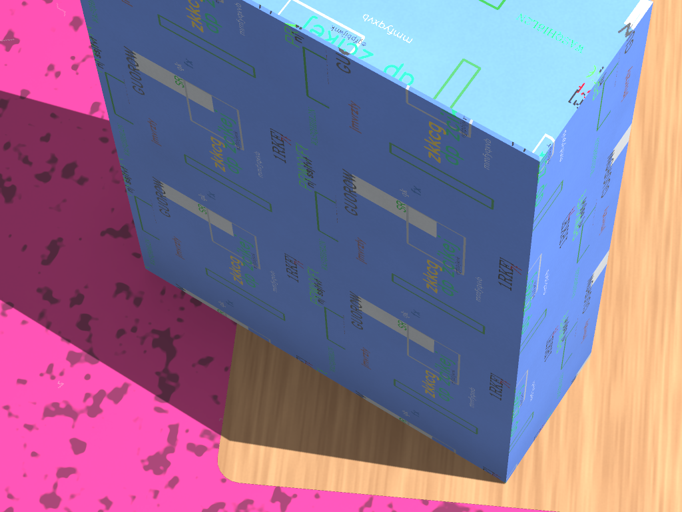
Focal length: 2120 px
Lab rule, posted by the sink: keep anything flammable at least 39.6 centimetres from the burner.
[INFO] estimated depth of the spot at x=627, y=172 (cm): 74.3
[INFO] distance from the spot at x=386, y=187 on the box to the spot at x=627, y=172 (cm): 19.8
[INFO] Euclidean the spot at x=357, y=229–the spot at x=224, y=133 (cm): 4.6
